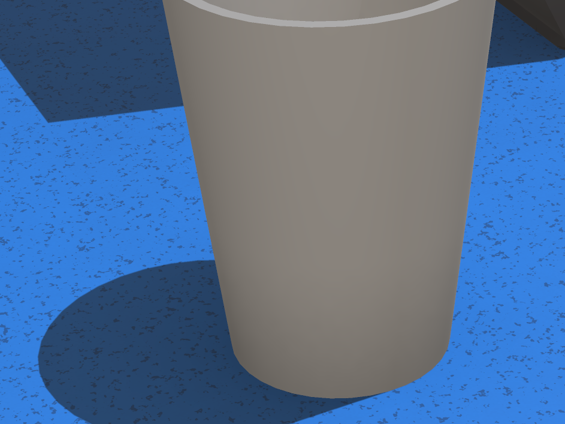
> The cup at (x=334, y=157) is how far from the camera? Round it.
46 cm
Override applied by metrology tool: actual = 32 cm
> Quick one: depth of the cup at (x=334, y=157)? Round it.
32 cm
